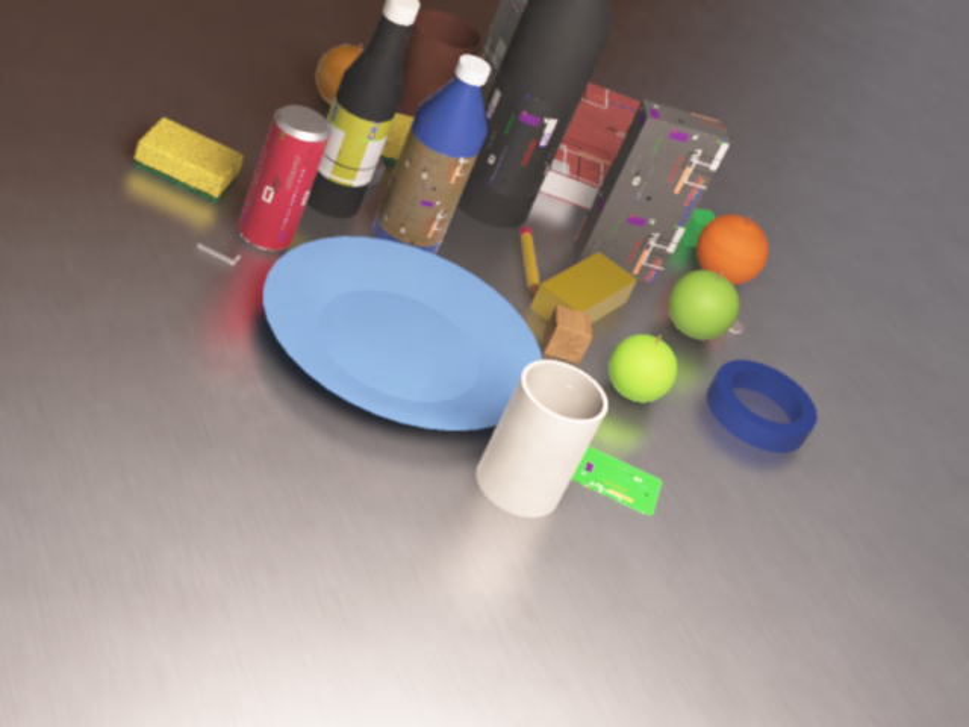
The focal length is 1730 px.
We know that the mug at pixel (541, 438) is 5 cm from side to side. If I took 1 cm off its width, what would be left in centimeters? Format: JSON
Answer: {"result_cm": 4}
